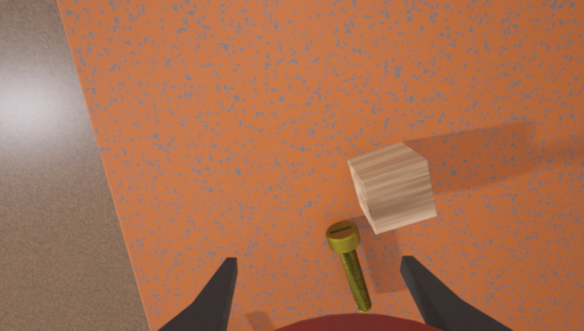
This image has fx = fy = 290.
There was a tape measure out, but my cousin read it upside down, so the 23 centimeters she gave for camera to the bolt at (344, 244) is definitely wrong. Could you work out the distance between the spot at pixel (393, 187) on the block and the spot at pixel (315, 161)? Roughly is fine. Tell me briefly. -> Around 5 centimeters, point to point.
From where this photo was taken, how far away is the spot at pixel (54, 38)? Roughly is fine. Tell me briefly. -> 80 centimeters, roughly.
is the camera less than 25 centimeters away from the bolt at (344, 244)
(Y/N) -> Y
